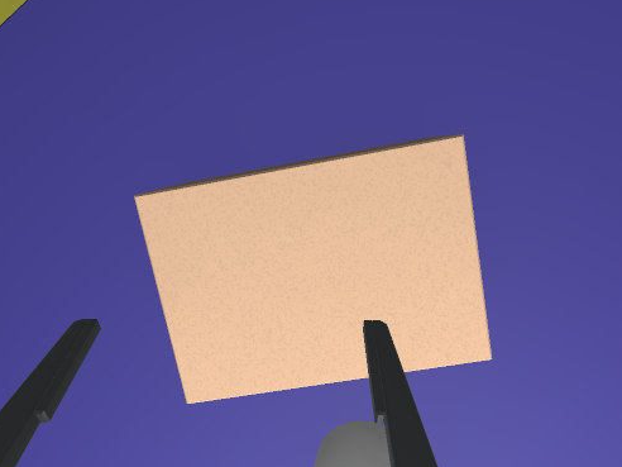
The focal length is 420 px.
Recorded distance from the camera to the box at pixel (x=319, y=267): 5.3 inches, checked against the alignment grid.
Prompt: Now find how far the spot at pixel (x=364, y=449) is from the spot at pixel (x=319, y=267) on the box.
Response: Approximately 3.5 inches

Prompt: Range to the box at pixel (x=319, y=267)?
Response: 5.3 inches

